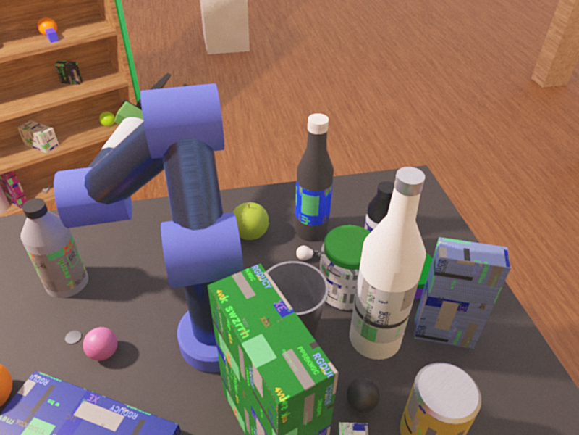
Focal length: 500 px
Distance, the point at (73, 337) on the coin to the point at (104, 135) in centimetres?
145.8 cm.
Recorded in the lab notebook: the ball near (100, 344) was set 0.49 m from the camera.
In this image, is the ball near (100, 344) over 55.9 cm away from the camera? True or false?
False.
